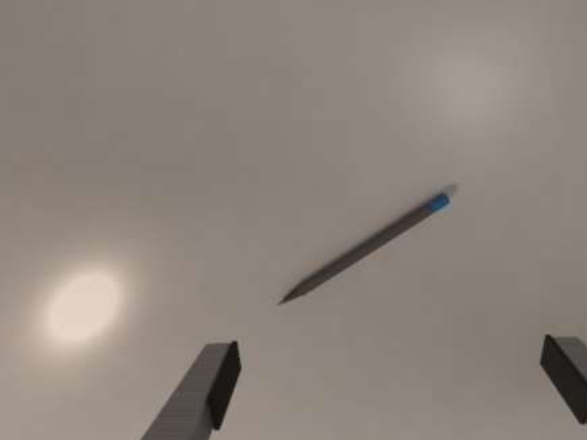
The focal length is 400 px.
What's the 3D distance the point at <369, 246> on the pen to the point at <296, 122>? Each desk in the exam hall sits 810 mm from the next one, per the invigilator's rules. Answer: 78 mm.
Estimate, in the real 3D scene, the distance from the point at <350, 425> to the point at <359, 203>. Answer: 183 mm.
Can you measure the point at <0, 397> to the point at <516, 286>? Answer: 337 mm.
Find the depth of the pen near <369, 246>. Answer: 220 mm.
